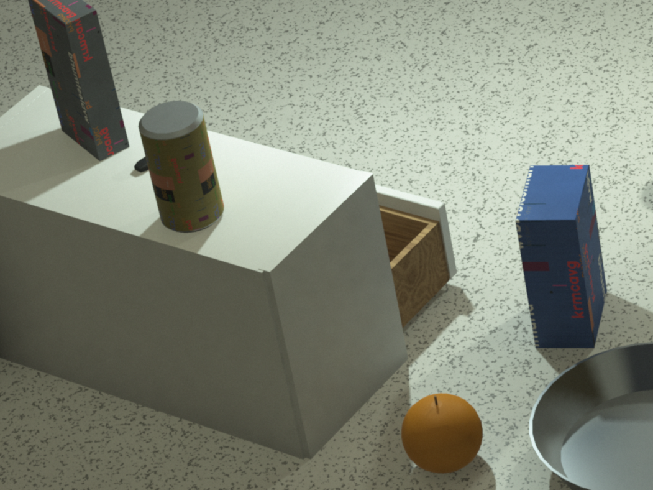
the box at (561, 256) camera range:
3.11 metres
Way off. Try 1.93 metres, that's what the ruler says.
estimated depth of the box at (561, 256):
1.93 metres
